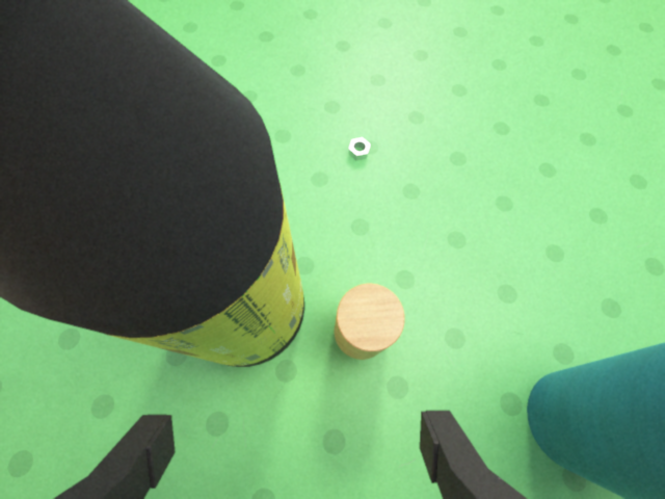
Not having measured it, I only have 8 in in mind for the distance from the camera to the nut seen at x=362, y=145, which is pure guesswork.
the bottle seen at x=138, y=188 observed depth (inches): 2
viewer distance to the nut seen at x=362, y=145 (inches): 10
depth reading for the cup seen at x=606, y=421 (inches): 5
